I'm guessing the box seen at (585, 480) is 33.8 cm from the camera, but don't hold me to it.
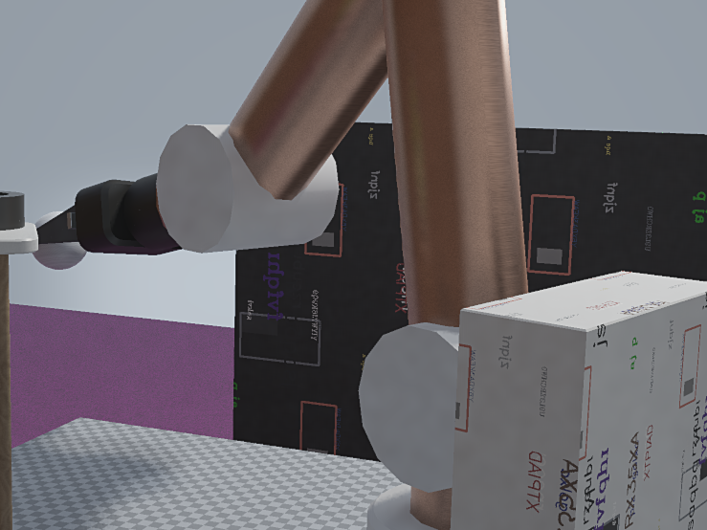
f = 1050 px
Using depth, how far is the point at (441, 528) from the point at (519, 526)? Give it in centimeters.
21.6
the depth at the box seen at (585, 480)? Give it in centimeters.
42.3
